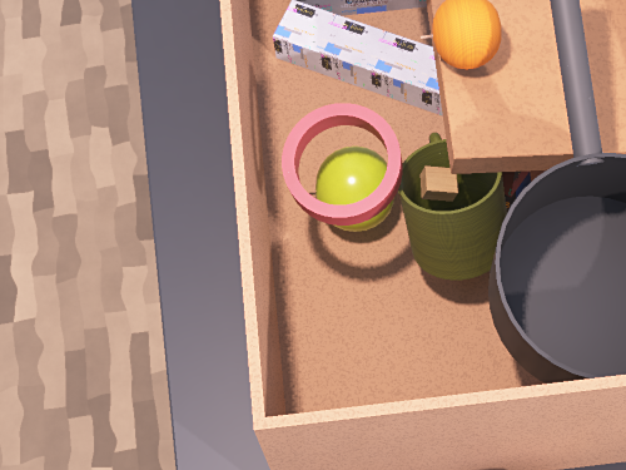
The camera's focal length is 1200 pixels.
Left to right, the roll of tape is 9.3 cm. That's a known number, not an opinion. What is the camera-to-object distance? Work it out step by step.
Actual size = 9.3 cm (given)
Edges: (289, 191), (396, 137)
Apparent size = sqrt((396 - 289)**2 + (191 - 137)**2) = 120 px
Depth = focal length * actual size / apparent size = 1200 * 9.3 / 120 = 93.0 cm
